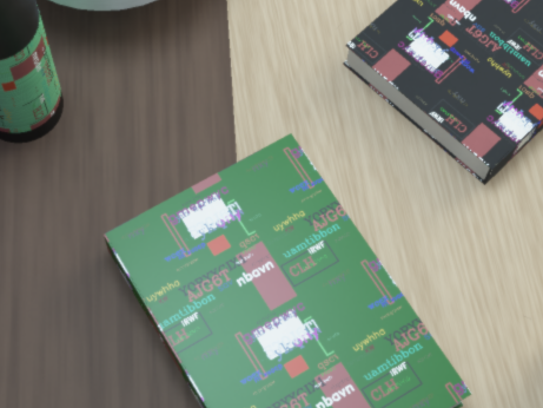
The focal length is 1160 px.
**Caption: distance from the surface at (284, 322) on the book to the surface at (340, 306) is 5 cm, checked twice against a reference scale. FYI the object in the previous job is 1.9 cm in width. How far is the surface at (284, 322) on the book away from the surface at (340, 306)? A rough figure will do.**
5 cm

